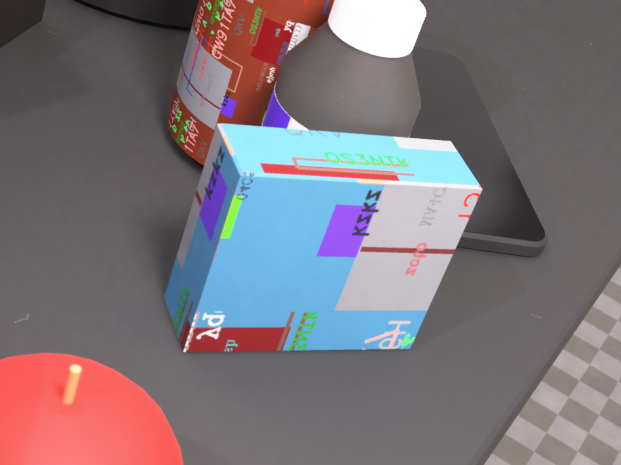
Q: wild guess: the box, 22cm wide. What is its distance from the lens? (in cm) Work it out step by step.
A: True size ≈ 8.9 cm
Opposite edges: (183, 236), (451, 256)
Apparent size = √((451 - 183)² + (256 - 236)²) = 269 px
Focal length ≈ 1280 px
Depth = focal length · true size / apparent size = 1280 · 8.9 / 269 = 42.3 cm
